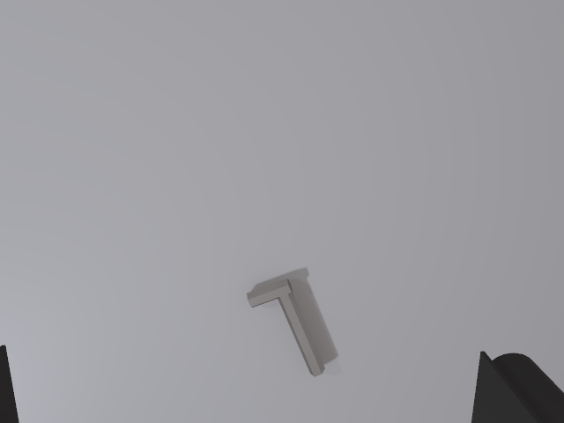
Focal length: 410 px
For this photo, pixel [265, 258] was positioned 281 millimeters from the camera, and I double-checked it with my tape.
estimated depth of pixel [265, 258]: 281 millimeters
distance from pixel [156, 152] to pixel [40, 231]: 98 millimeters
